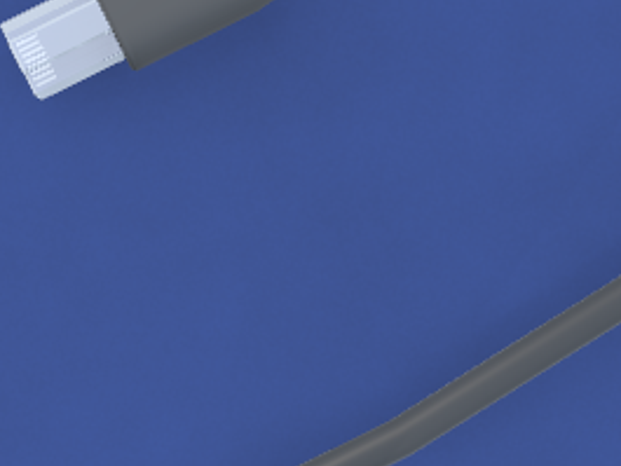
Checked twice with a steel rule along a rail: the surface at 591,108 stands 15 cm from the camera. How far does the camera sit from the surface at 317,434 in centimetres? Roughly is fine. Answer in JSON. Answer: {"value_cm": 15}
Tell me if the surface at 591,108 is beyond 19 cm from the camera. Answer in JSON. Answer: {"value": false}
